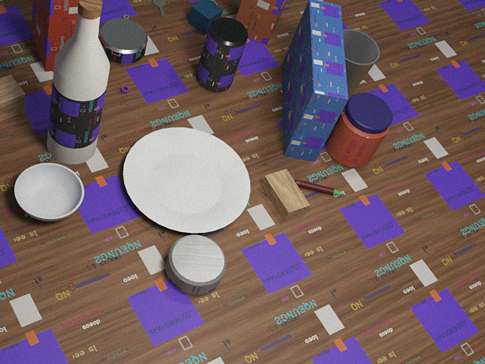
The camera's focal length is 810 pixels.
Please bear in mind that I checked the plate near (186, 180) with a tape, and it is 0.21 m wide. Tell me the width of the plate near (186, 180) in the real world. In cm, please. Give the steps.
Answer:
Physical span ≈ 21.0 cm (as stated)
So the width is 21.0 cm.
